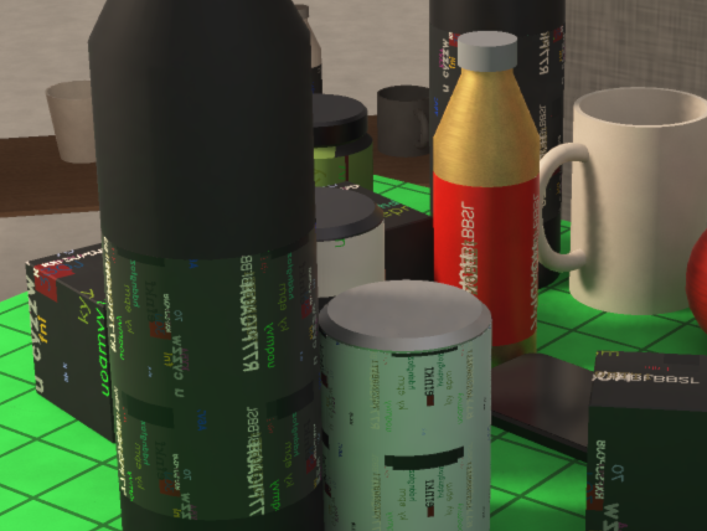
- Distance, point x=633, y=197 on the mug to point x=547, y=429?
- 0.185 meters.
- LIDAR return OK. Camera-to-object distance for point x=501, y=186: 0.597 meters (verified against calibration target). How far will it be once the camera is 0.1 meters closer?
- 0.497 meters.
